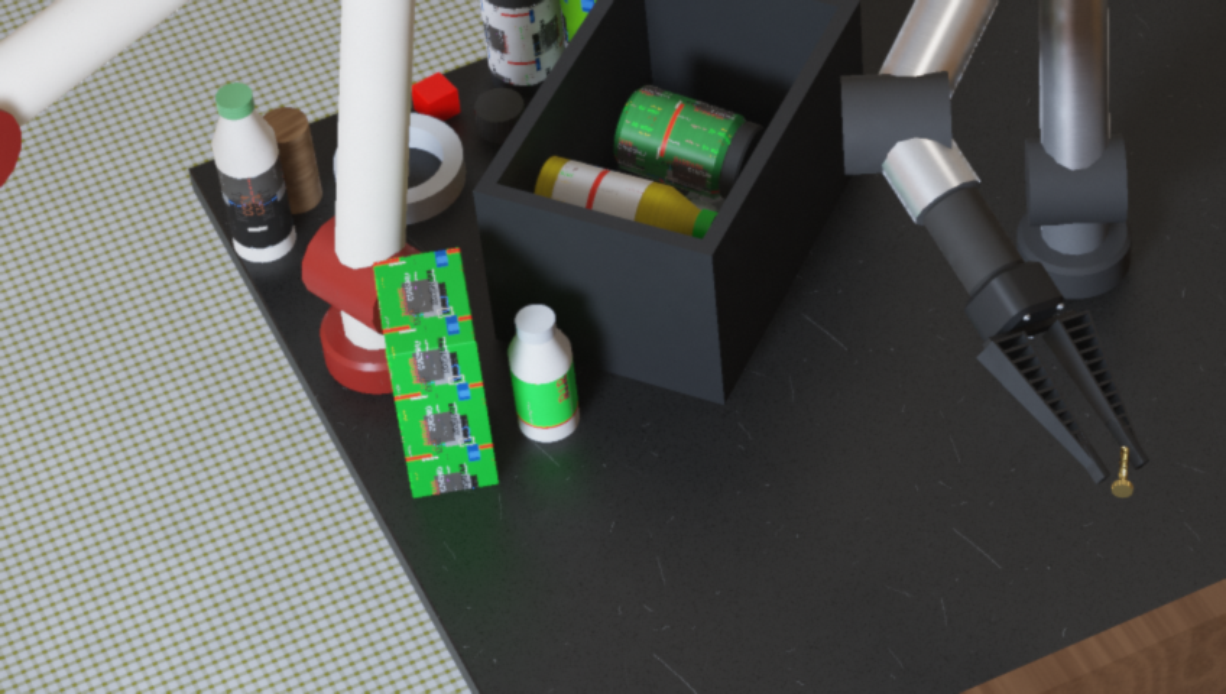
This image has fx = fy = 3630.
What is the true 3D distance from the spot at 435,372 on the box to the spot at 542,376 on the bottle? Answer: Approximately 11 cm.
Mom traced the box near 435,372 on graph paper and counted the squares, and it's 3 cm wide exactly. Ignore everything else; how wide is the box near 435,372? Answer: 3 cm.
